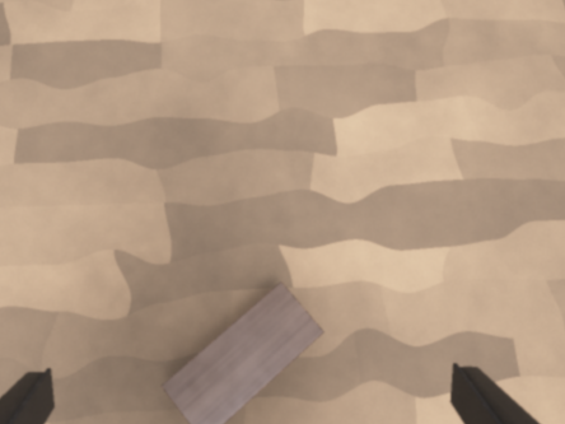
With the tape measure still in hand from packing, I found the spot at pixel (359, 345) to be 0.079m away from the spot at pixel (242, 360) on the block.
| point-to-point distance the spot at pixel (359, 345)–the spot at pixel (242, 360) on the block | 0.079m. |
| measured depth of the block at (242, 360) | 0.275m. |
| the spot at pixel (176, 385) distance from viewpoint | 0.268m. |
